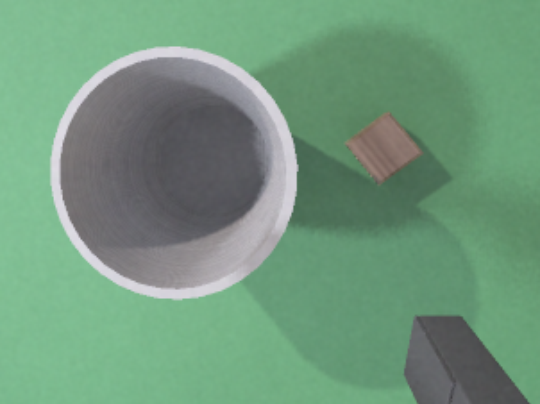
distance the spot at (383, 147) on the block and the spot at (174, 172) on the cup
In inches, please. about 3.4 inches
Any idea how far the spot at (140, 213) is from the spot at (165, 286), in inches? about 2 inches
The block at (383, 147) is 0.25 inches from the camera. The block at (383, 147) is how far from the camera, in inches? That 0.25 inches doesn't fit this picture. I'd estimate 9.7 inches.
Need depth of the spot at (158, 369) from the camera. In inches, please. about 11.1 inches
